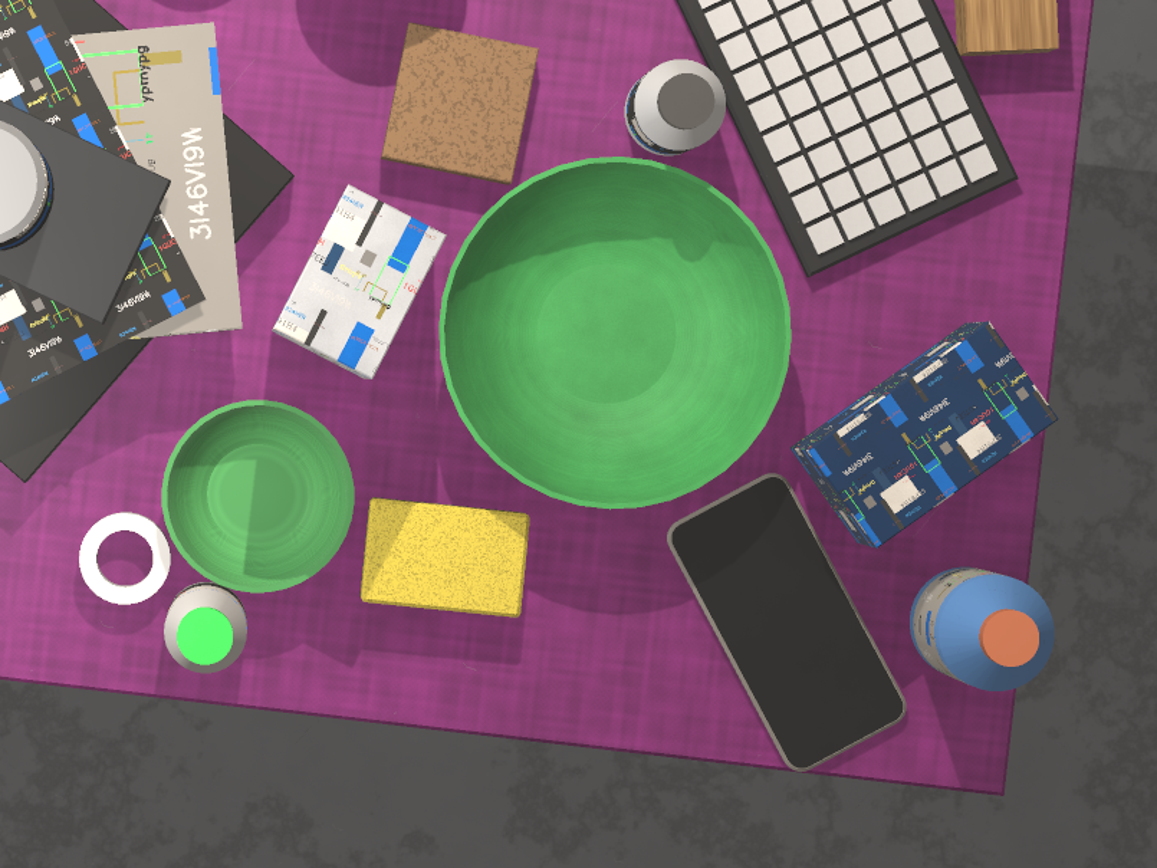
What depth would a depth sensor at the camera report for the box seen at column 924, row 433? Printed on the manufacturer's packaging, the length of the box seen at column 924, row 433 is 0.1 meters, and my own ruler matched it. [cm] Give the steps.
Real size ≈ 10.0 cm (given)
Opposite edges: (827, 502), (1020, 365)
Size in pixels = sqrt((1020 - 827)^2 + (502 - 365)^2) = 237 px
Focal length ≈ 4570 px
Depth = focal length * real size / size in pixels = 4570 * 10.0 / 237 = 192.8 cm
